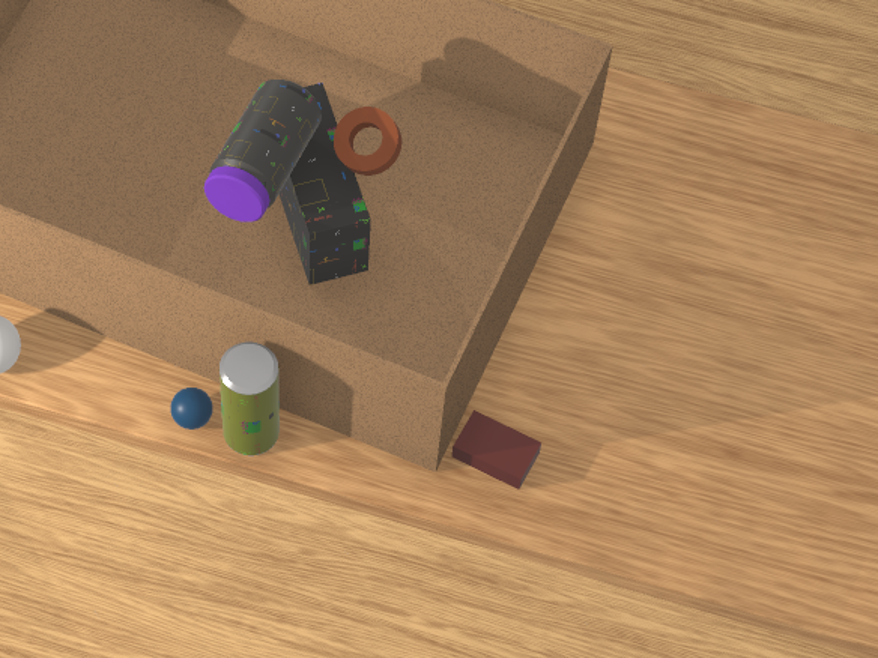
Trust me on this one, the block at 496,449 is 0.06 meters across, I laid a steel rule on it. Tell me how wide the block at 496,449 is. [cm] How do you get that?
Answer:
Actual span = 6.0 cm (as stated)
There's nothing to calculate: the width is 6.0 cm.
